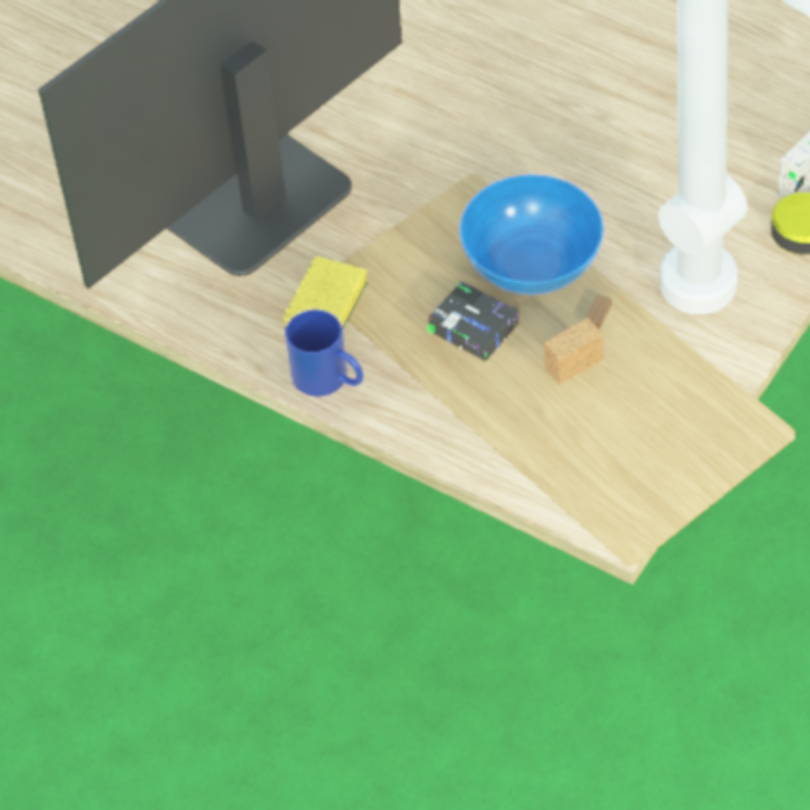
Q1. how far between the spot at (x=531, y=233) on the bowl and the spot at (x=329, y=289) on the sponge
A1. about 0.28 m

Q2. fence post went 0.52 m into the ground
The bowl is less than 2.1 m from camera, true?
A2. no

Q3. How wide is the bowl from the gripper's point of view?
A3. about 0.18 m

